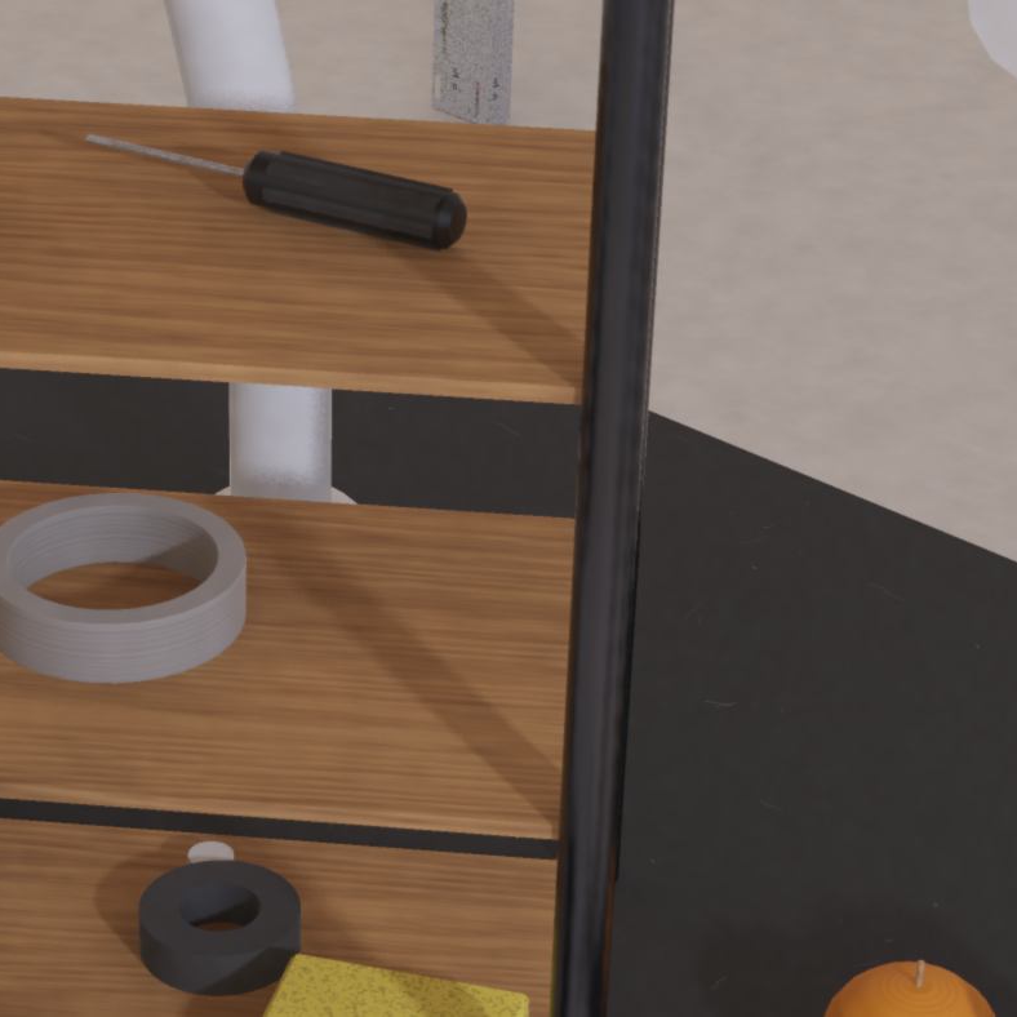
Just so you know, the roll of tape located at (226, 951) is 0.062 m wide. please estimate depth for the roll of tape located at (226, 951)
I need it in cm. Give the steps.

True size: about 6.2 cm (as stated)
Edge pixels: (140, 927), (300, 927)
Apparent size = 300 - 140 = 160 px
Focal length: about 3150 px
Distance = focal length * true size / apparent size = 3150 * 6.2 / 160 = 122.1 cm
